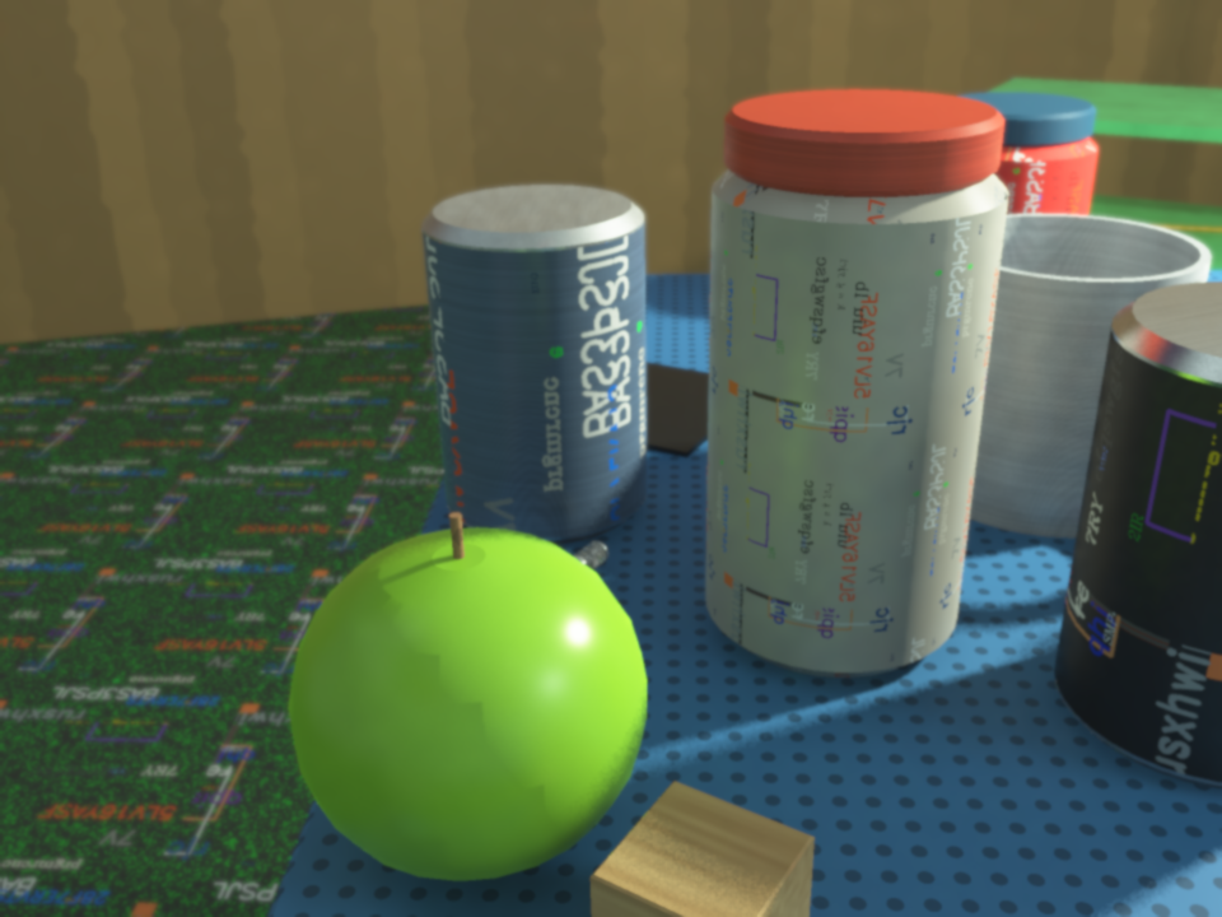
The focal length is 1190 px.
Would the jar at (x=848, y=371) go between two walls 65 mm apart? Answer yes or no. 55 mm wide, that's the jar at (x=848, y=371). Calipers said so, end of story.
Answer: Yes.
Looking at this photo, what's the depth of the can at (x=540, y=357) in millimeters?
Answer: 290 mm.
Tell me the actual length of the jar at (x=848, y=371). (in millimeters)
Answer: 123 mm.
